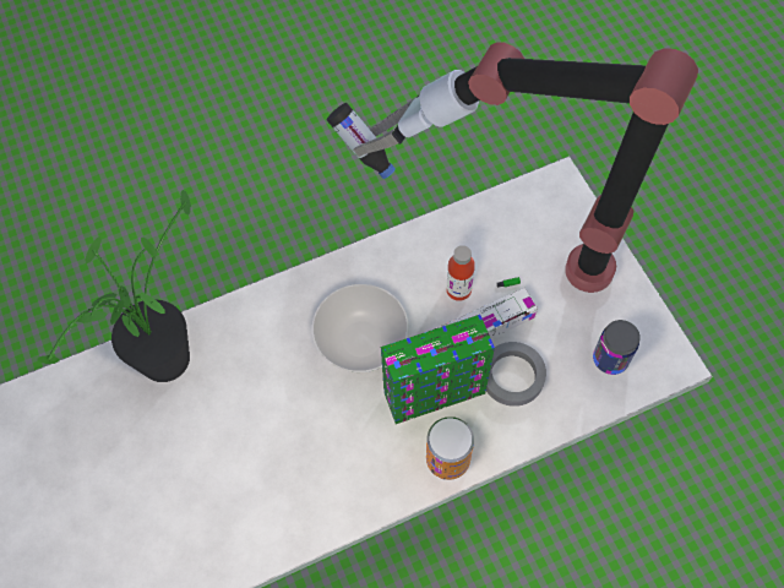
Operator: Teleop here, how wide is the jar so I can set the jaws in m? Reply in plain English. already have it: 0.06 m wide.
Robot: 0.06 m wide.
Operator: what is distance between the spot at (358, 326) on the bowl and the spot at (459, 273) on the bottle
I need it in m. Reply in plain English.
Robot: It comes to 0.2 m.
